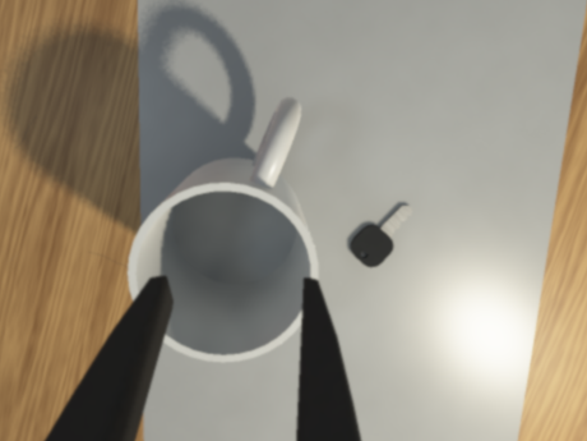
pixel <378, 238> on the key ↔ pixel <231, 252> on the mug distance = 81mm
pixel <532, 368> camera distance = 315mm
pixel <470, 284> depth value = 299mm
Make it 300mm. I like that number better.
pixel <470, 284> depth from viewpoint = 299mm
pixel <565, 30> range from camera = 270mm
